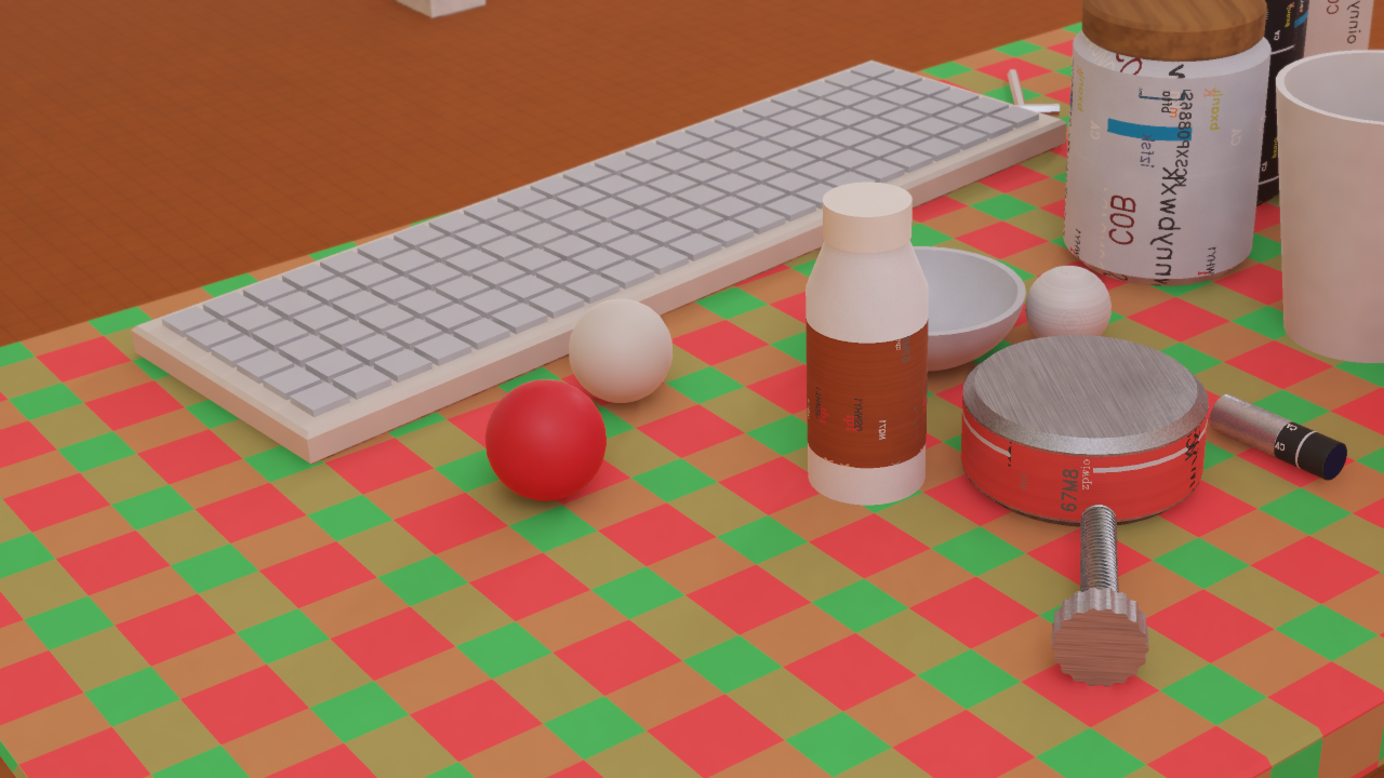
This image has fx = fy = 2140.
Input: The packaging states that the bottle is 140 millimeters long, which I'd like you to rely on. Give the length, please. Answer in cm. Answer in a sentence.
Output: The overall length of the bottle works out to 14 centimeters.
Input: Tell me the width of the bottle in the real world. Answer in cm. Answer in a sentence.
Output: The bottle has a width of 5.1 centimeters.
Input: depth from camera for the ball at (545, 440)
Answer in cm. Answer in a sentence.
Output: The camera is separated from the ball at (545, 440) by 91.3 centimeters.
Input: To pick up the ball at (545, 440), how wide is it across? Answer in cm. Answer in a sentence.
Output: The ball at (545, 440) measures 5.2 centimeters across.
